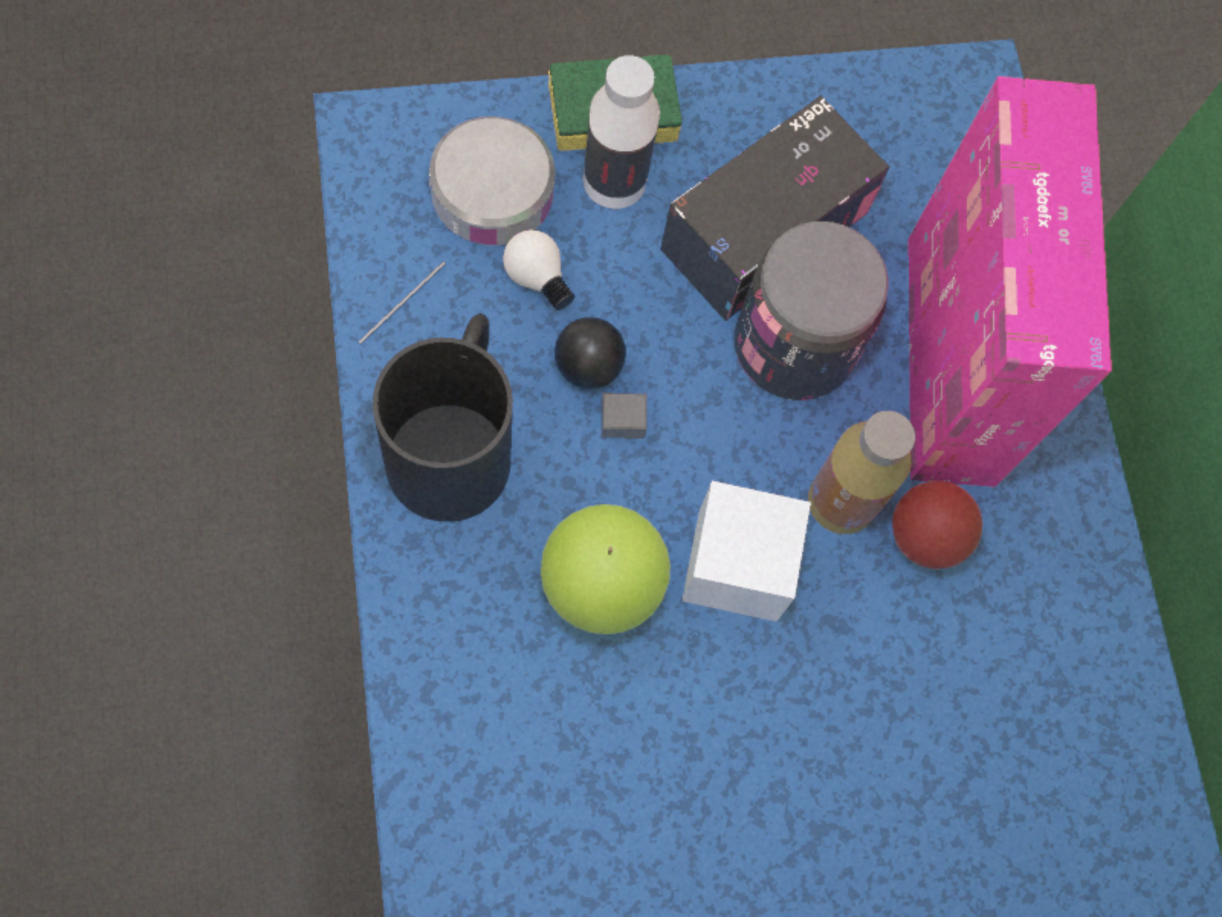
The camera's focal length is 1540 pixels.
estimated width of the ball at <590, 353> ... 46 mm.
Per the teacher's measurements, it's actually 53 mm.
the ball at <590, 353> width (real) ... 53 mm.
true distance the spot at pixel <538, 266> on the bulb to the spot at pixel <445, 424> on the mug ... 141 mm.
